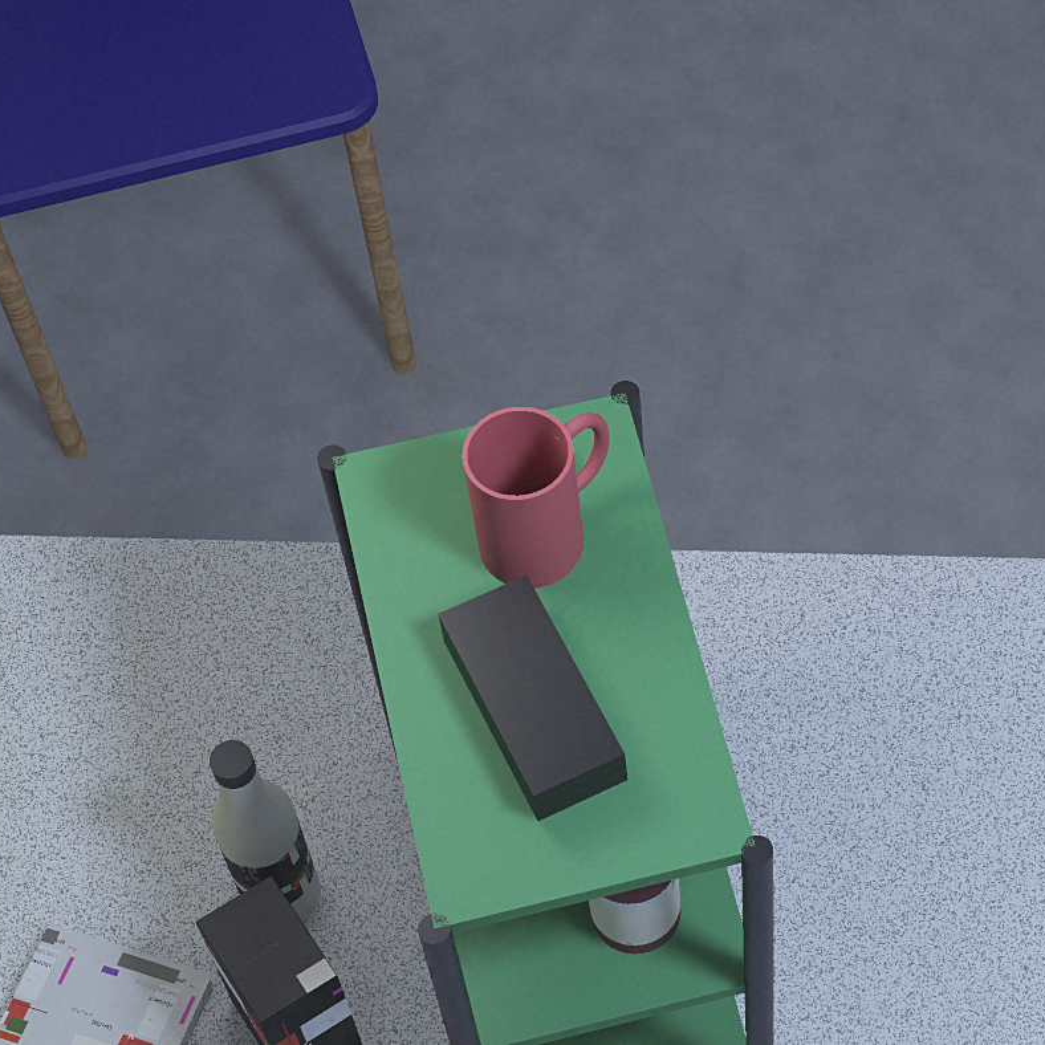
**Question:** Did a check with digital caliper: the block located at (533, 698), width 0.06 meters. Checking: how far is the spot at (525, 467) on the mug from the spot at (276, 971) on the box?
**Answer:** 0.4 meters

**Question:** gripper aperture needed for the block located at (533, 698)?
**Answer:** According to the information above, 0.06 meters.

